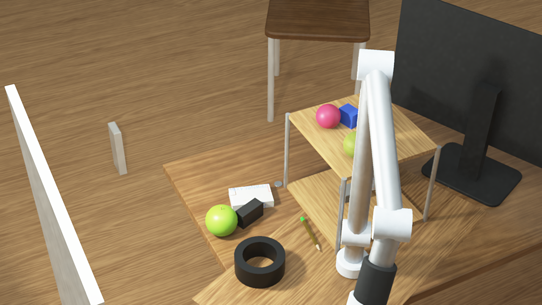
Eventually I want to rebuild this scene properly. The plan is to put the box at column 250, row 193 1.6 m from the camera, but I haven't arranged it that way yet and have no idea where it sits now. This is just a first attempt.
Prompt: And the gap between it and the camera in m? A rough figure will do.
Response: 1.8 m

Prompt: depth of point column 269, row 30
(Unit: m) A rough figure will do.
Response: 3.1 m

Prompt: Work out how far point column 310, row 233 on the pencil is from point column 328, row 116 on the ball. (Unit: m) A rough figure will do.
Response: 0.3 m

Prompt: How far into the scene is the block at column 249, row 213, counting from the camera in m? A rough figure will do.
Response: 1.7 m

